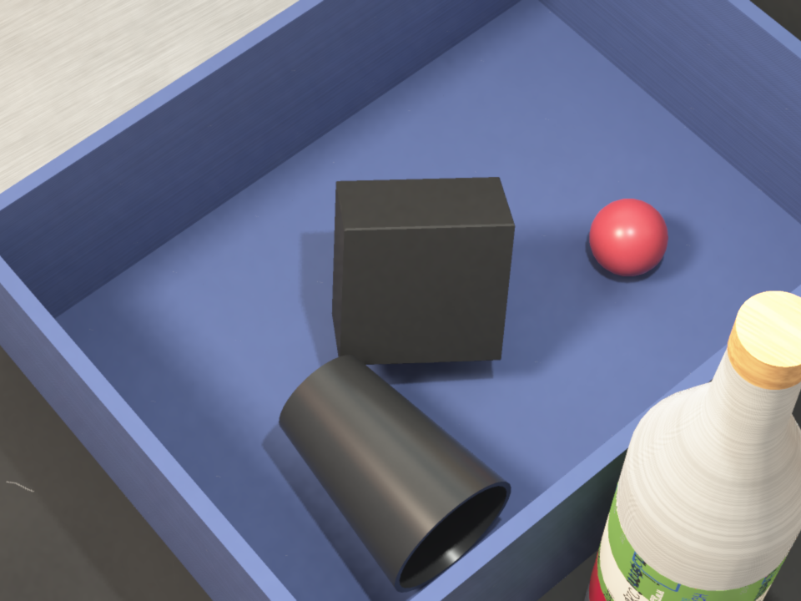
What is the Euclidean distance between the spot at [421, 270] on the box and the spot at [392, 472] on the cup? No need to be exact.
The distance is about 11 centimeters.
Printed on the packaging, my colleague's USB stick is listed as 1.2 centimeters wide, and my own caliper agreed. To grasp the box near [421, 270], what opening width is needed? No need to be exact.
Around 9 centimeters, I'd say.
